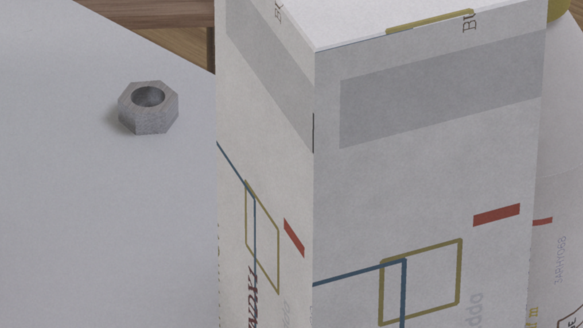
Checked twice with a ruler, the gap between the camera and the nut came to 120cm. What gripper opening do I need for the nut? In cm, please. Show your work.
Depth = 120.0 cm (from the question)
Edges: (118, 110), (178, 105)
Size in pixels = sqrt((178 - 118)^2 + (110 - 105)^2) = 60 px
Focal length: about 2830 px
Physical size = depth * size in pixels / focal length = 120.0 * 60 / 2830 = 2.5 cm
